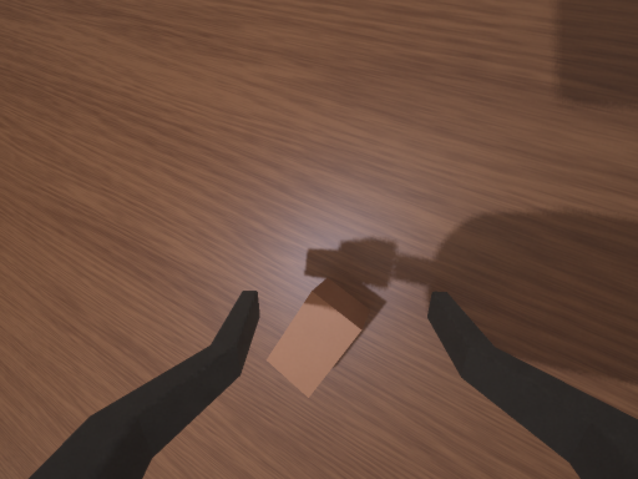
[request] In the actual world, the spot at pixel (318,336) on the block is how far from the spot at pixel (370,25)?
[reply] 139 millimeters
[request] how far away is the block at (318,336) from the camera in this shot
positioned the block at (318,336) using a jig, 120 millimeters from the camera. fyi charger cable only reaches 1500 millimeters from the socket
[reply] 120 millimeters
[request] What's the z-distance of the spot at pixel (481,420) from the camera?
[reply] 121 millimeters
